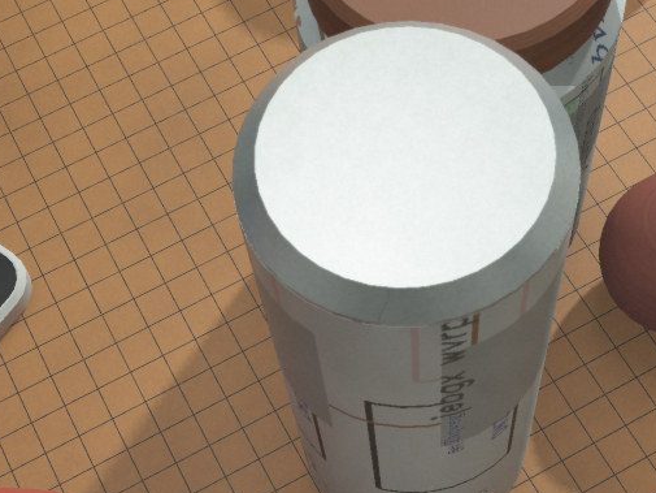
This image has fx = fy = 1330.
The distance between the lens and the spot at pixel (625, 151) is 13.7 inches.
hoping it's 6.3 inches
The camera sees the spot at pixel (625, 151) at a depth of 13.7 inches.
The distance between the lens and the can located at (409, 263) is 7.5 inches.
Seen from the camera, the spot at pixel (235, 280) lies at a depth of 13.4 inches.
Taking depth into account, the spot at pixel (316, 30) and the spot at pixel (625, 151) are 4.8 inches apart.
